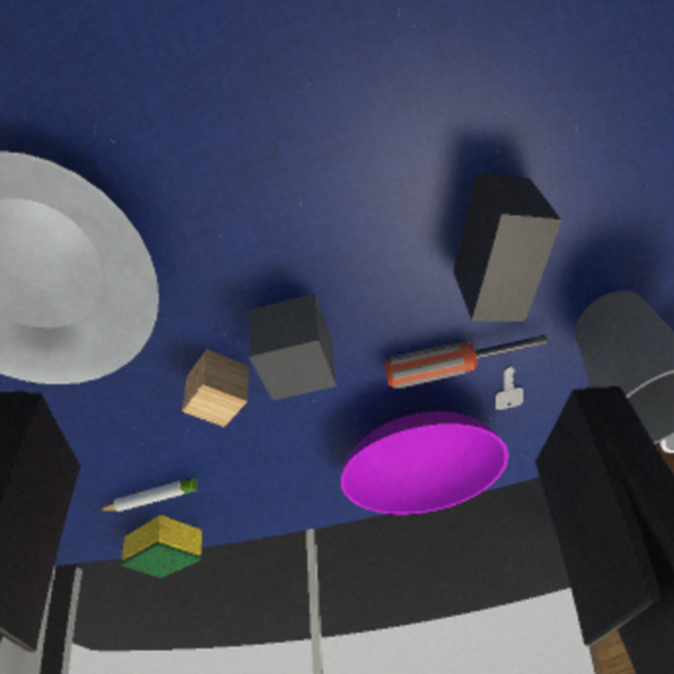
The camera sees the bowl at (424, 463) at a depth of 0.488 m.
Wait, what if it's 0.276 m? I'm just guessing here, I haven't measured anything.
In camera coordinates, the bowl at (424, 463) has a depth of 0.488 m.
